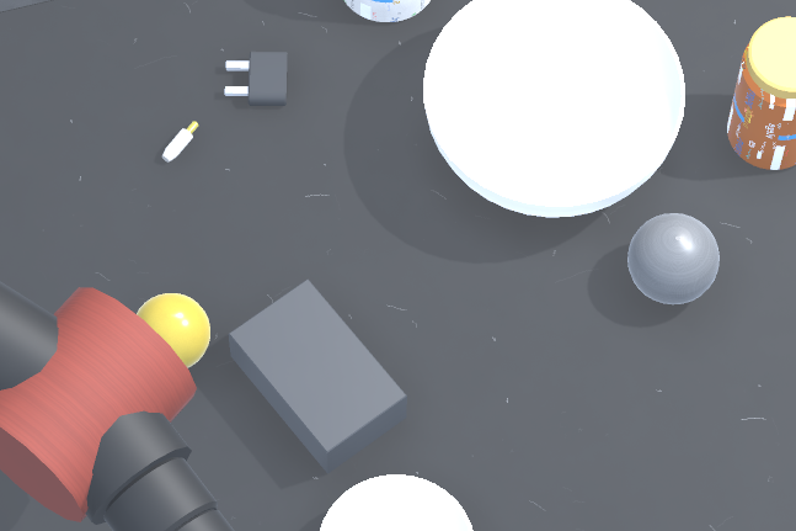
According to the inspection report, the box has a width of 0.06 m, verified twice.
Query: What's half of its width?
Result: 0.03 m
